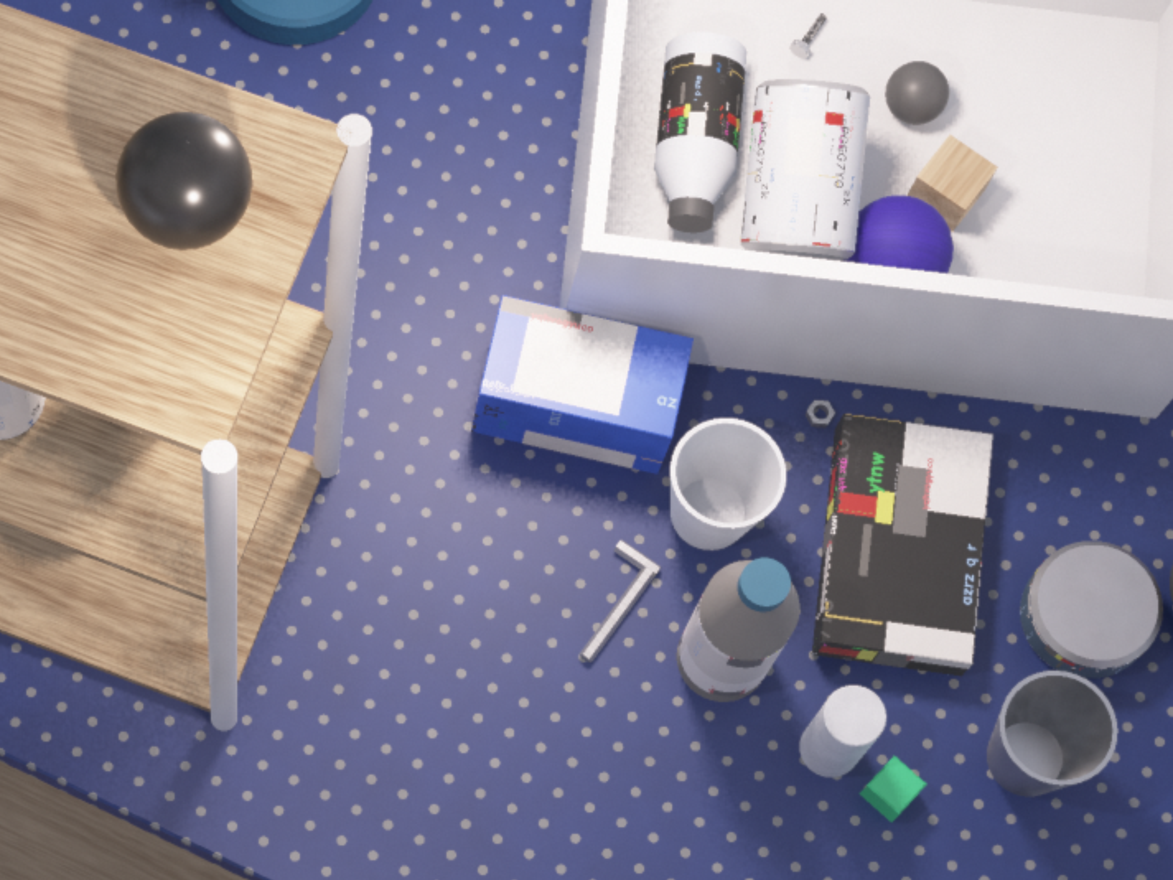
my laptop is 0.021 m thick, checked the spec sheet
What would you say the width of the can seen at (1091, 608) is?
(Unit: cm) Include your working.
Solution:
Depth ~ 201.4 cm
Edges: (1042, 658), (1140, 560)
Size in pixels = sqrt((1140 - 1042)**2 + (658 - 560)**2) = 139 px
Focal length ~ 3140 px
Physical size = depth * size in pixels / focal length = 201.4 * 139 / 3140 = 8.9 cm
